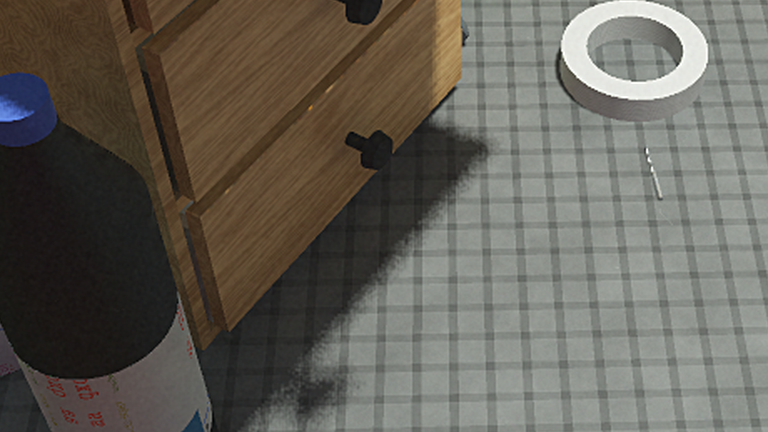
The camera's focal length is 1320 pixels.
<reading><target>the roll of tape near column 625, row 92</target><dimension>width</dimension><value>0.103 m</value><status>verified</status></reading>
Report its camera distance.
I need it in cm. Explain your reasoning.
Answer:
True size = 10.3 cm, as given
Edge pixels: (561, 60), (707, 60)
Size in pixels = 707 − 561 = 146 px
Distance from the camera = focal length × true size ÷ size in pixels = 1320 × 10.3 ÷ 146 = 93.1 cm
